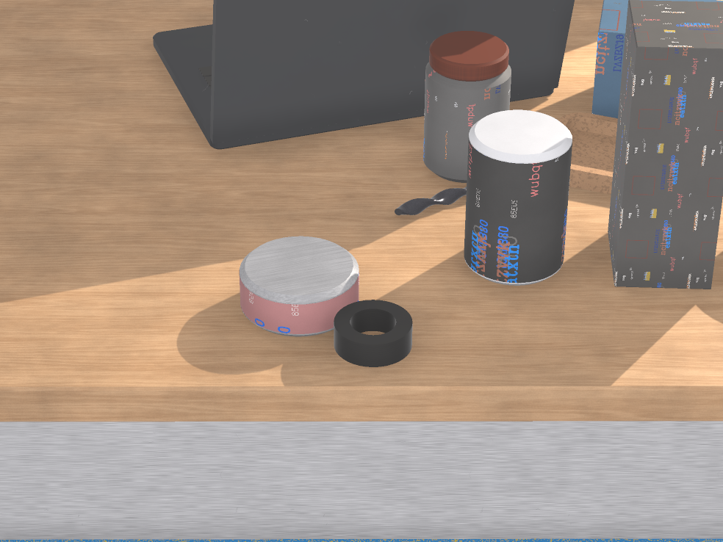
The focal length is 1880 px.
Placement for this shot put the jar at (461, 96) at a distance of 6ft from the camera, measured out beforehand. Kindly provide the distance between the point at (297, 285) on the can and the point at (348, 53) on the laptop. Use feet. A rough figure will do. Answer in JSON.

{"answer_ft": 1}

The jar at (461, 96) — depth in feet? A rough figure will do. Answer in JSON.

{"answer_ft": 6}

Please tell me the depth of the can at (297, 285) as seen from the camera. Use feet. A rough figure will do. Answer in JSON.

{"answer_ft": 5}

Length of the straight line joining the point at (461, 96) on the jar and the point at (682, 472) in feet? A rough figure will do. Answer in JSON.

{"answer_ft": 4}

